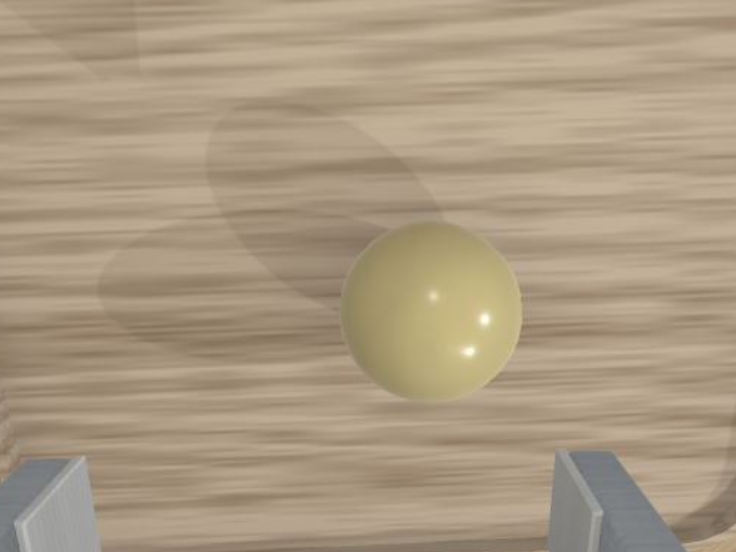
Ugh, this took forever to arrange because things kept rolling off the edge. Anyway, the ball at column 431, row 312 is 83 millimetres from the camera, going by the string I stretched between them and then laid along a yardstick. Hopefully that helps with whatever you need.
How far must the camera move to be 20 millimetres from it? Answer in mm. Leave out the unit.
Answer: 63
